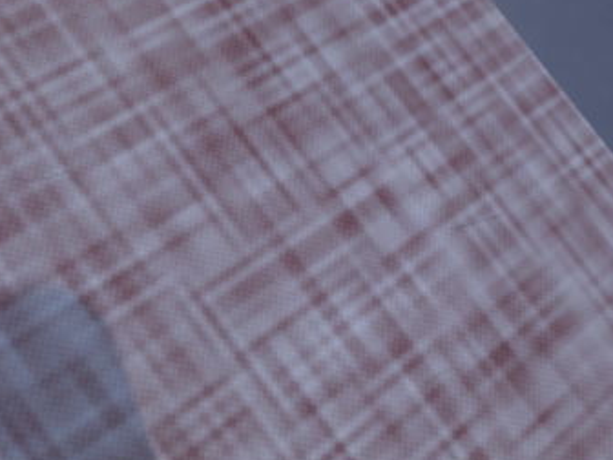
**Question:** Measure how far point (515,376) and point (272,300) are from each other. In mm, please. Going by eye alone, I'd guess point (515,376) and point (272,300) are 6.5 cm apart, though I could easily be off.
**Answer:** 83

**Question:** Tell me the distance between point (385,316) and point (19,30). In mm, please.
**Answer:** 144

